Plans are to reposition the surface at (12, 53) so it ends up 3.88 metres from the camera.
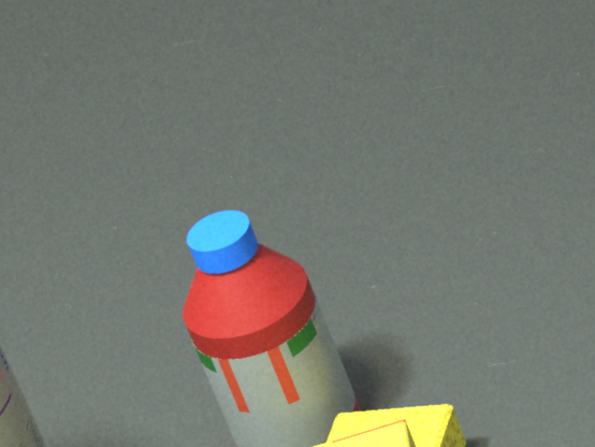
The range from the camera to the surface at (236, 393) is 1.87 metres.
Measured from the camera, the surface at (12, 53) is 2.3 metres away.
